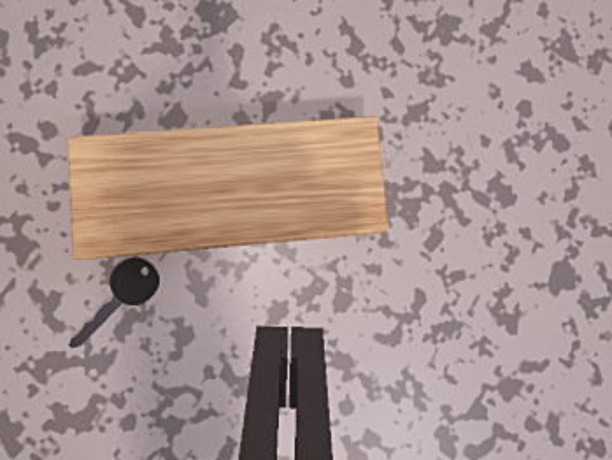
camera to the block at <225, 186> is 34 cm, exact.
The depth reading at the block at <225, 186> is 34 cm.
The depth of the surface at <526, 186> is 39.8 cm.
